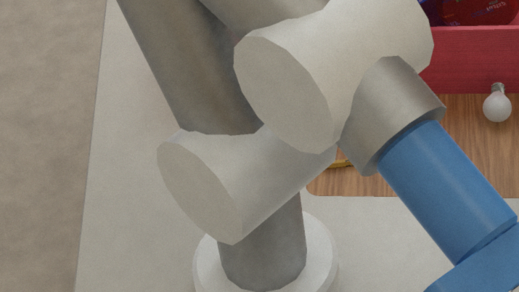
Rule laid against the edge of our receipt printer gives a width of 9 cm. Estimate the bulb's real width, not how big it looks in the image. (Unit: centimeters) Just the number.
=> 2.3
